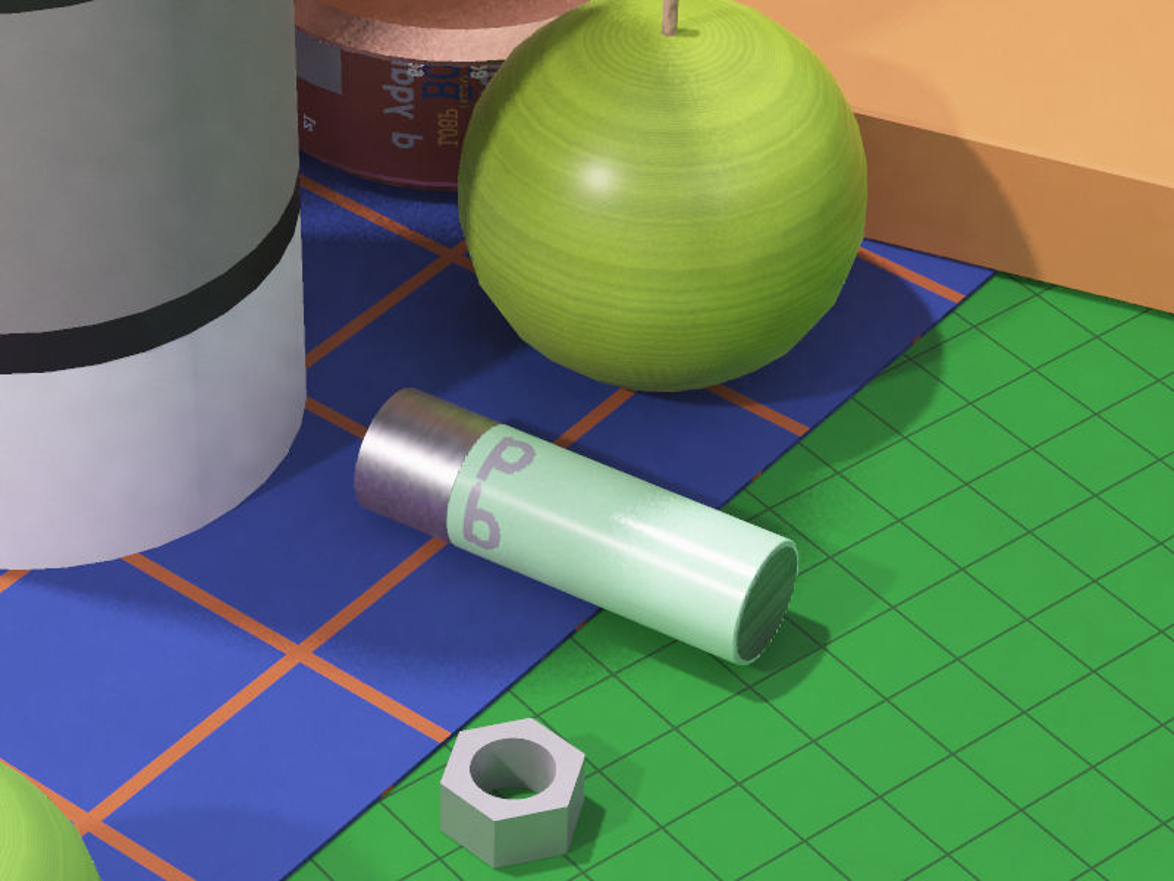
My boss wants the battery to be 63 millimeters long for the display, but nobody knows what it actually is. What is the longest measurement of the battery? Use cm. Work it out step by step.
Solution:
Depth ≈ 59.1 cm
Edge pixels: (363, 438), (786, 611)
Size in the image = sqrt((786 - 363)^2 + (611 - 438)^2) = 457 px
Focal length ≈ 3750 px
Real size = depth * size in the image / focal length = 59.1 * 457 / 3750 = 7.2 cm
